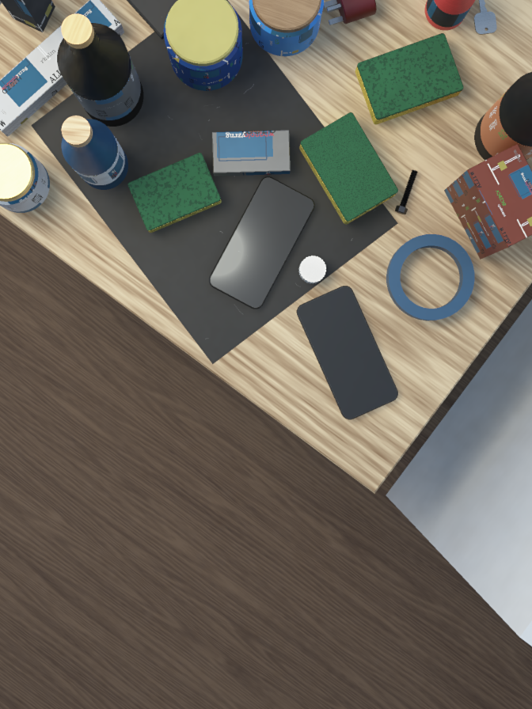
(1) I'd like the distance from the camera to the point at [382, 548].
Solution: About 209 cm.
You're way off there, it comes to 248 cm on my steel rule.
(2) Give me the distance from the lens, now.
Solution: 248 cm.
